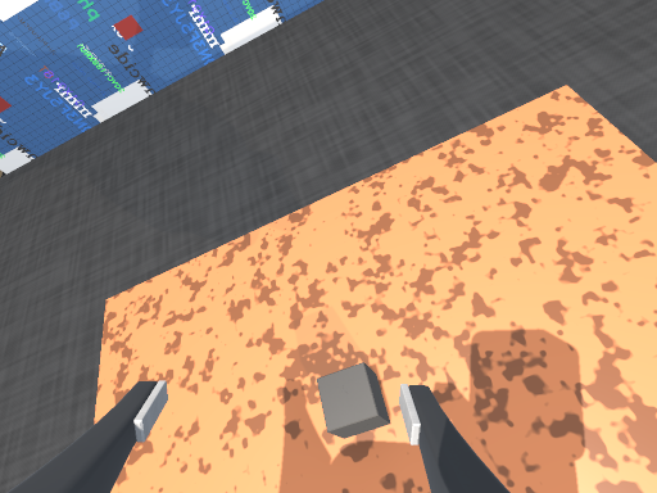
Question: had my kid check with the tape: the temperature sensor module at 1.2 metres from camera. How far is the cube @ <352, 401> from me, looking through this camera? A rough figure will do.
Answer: approximately 0.19 metres

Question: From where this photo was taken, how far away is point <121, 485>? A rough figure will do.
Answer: approximately 0.23 metres

